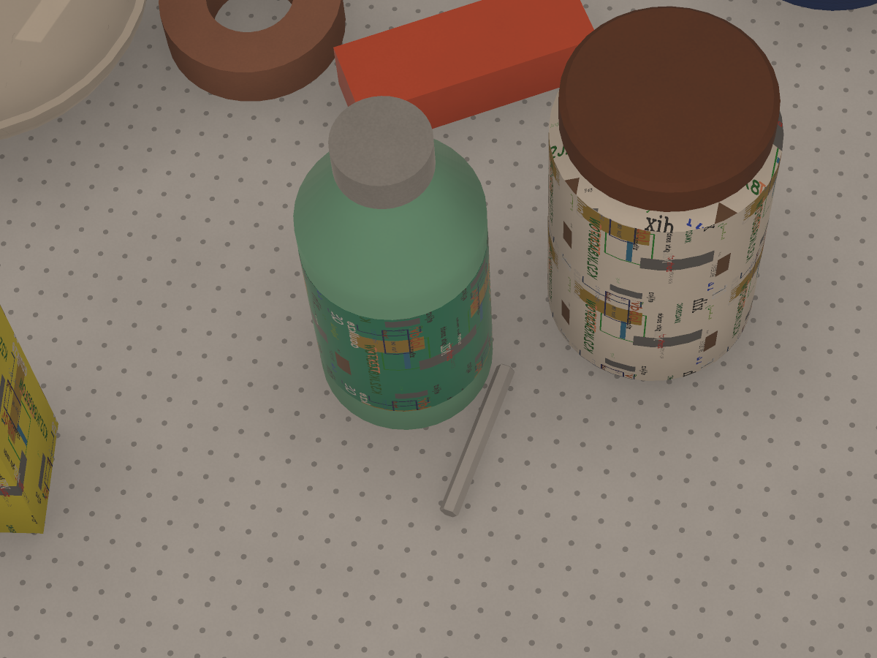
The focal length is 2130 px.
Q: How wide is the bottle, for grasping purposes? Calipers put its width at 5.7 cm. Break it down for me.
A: Actual span ~ 5.7 cm (as stated)
No estimate is needed, so the answer is 5.7 cm.
